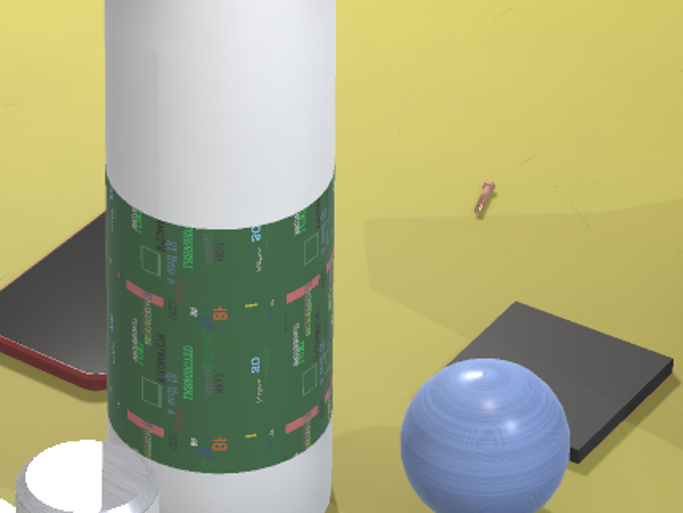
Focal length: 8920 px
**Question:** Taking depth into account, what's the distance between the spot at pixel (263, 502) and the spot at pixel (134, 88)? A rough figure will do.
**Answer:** 0.2 metres.

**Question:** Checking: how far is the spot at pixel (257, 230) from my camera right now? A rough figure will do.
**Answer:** 3.4 metres.

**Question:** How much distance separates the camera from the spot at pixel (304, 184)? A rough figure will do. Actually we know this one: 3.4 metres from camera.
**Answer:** 3.4 metres.

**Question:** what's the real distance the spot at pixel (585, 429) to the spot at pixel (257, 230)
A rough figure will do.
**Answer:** 0.2 metres.

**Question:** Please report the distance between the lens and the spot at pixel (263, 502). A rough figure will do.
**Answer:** 3.5 metres.

